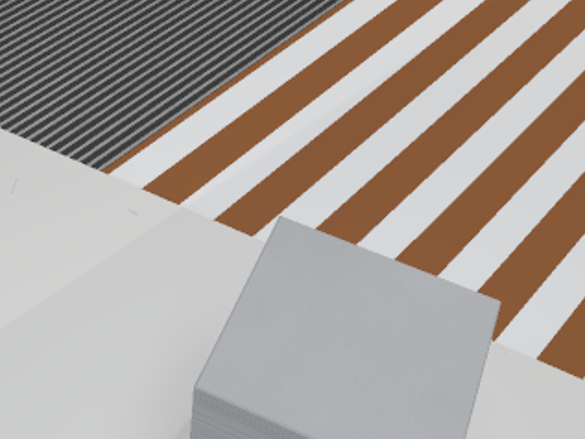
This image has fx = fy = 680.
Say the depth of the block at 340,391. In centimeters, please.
16.9 cm
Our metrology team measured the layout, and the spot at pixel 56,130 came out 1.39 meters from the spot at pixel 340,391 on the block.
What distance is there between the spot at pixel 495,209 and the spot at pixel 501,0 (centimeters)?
15.2 cm
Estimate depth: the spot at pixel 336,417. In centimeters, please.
16 cm
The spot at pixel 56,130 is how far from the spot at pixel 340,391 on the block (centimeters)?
139 cm
